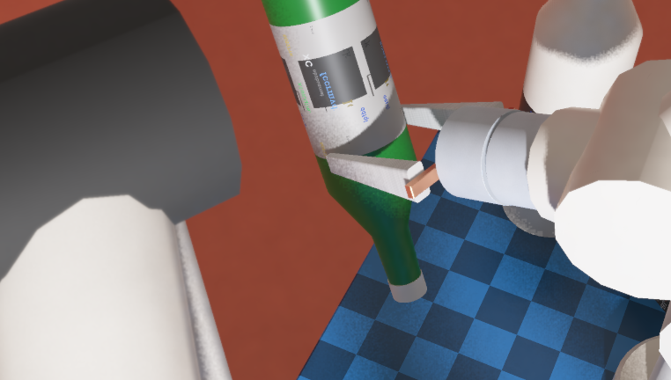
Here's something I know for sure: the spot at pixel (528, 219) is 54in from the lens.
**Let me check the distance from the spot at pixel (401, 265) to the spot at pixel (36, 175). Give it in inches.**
It comes to 31.2in.

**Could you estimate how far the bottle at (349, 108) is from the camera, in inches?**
The depth is 41in.

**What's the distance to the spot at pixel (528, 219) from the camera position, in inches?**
From what you told me, 54in.

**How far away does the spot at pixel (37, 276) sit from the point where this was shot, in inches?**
15.7in from the camera.

